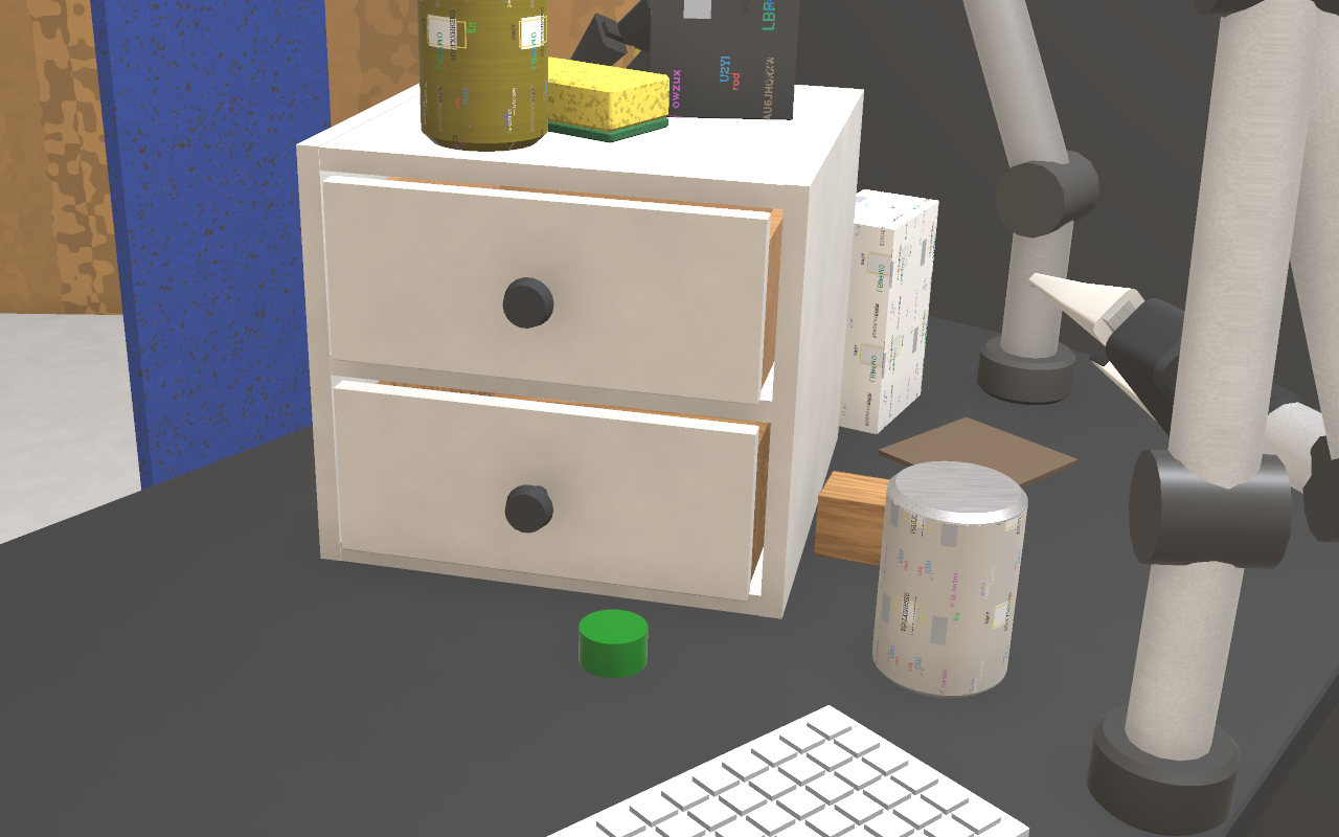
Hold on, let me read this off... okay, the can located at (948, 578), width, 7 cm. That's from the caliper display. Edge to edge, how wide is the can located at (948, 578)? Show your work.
Physical size ≈ 7.0 cm (your figure)
No estimate is needed, so the answer is 7.0 cm.
